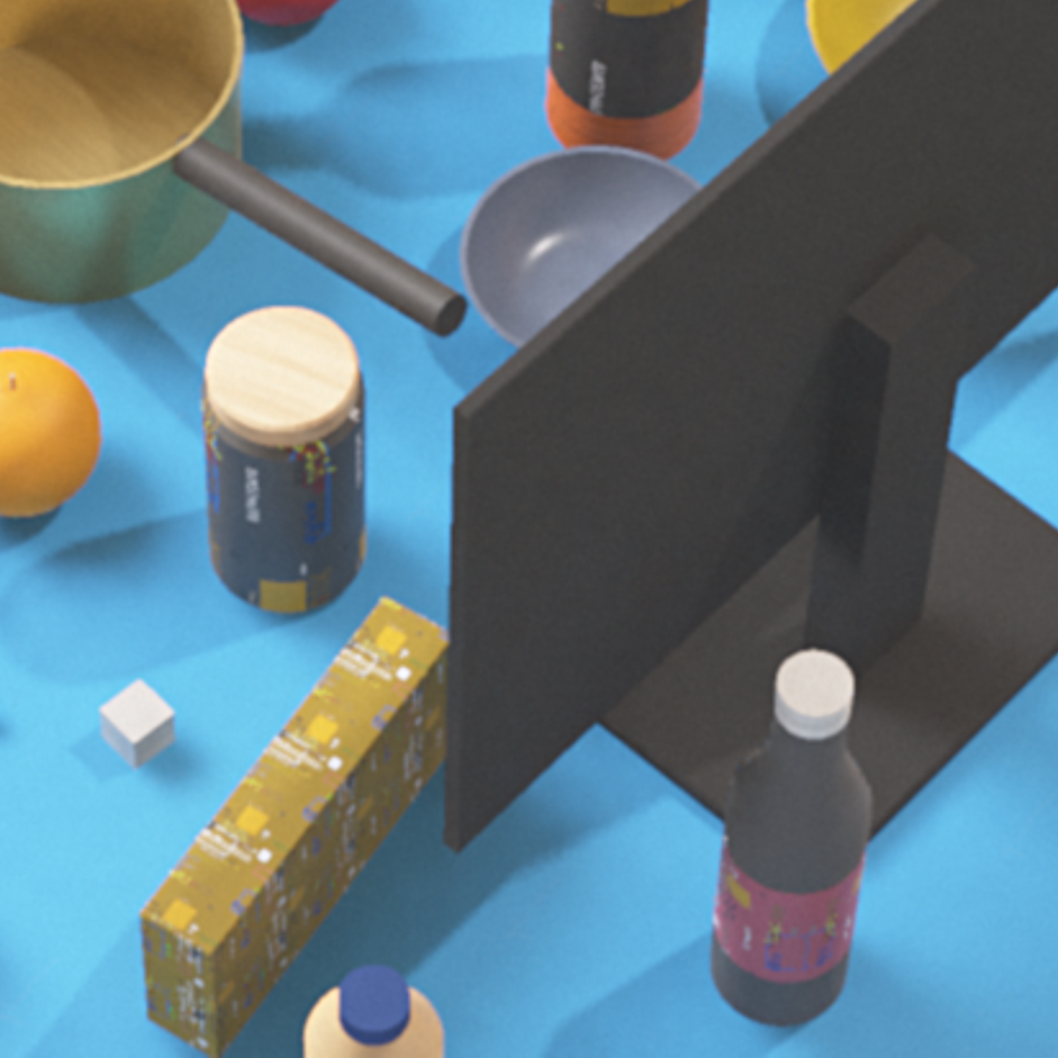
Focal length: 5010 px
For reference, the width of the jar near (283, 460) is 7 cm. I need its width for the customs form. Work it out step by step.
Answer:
Physical size = 7.0 cm (given)
So the width is 7.0 cm.
